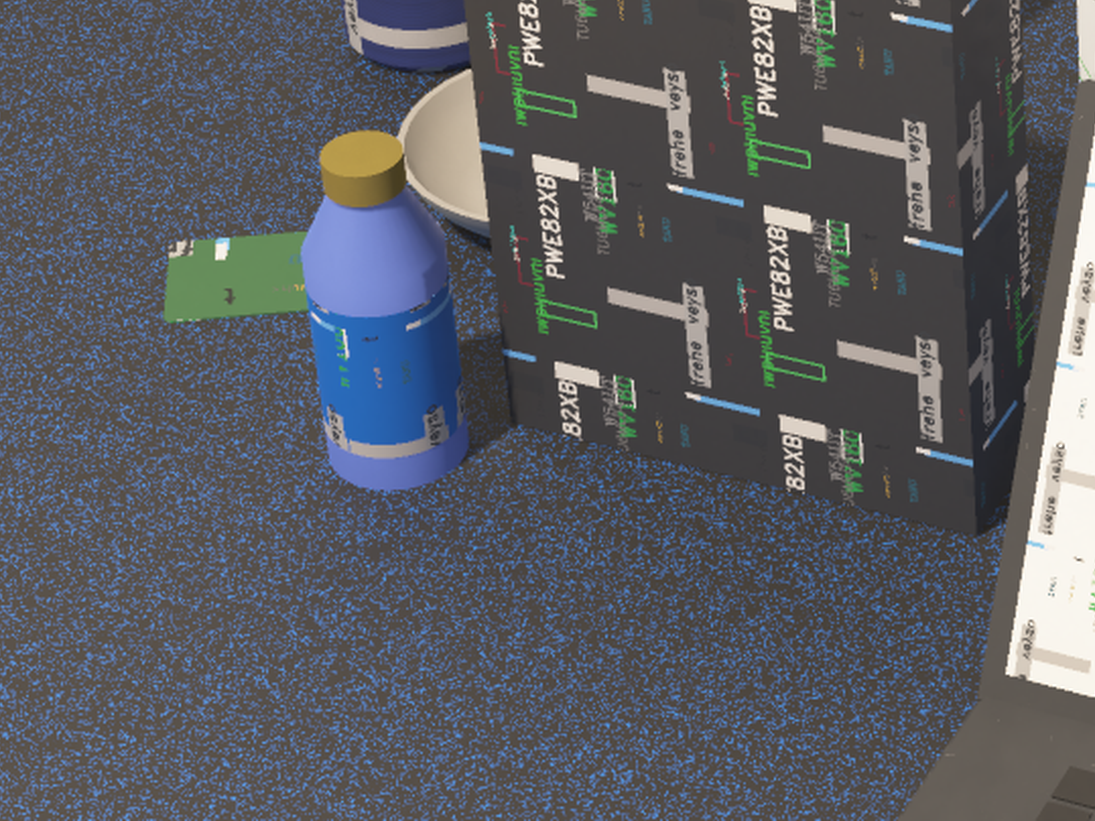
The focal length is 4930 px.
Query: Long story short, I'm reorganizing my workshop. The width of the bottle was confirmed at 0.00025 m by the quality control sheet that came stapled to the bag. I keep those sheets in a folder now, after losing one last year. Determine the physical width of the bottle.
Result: About 0.05 m, going by the photo. Is 0.00025 m a typo?
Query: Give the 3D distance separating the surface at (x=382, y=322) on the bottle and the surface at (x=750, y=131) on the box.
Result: 0.16 m
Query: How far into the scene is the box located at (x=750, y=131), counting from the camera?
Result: 1.73 m
